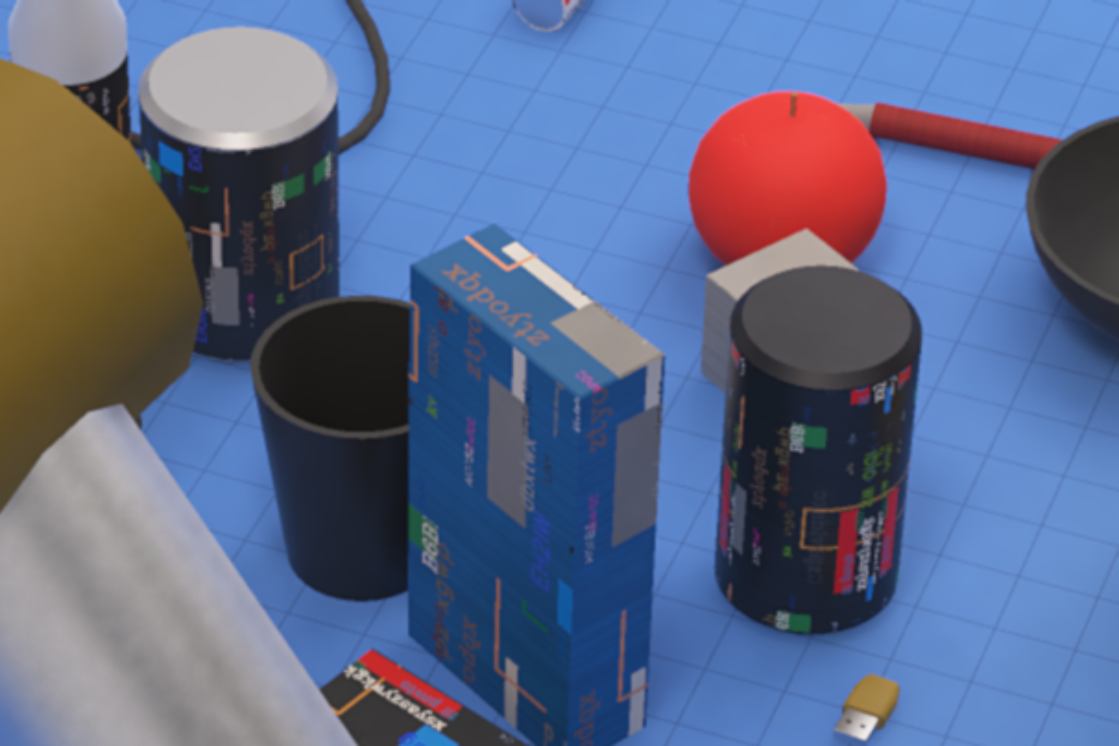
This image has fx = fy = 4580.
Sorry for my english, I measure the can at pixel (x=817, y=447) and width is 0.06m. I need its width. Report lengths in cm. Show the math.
Actual span ≈ 6.0 cm (from the question)
No estimate is needed, so the answer is 6.0 cm.
